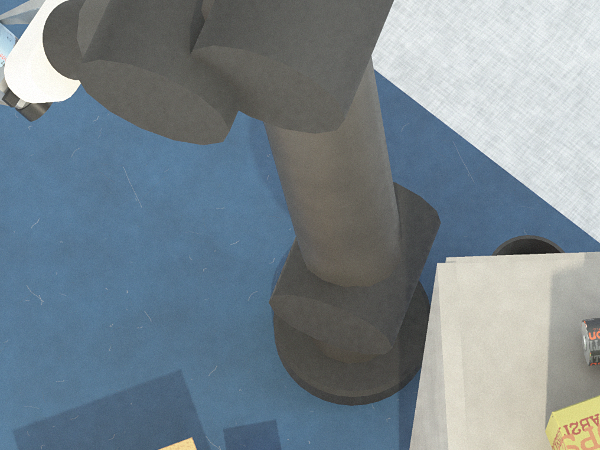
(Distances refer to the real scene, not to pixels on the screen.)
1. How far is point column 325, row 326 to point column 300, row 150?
Roughly 1 foot.
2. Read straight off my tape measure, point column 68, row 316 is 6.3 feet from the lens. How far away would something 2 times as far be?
12.6 feet.
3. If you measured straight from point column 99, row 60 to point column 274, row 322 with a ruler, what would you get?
Roughly 1.9 feet.
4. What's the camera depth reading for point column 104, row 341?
Roughly 6.3 feet.
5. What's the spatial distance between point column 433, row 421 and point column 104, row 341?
Roughly 2 feet.
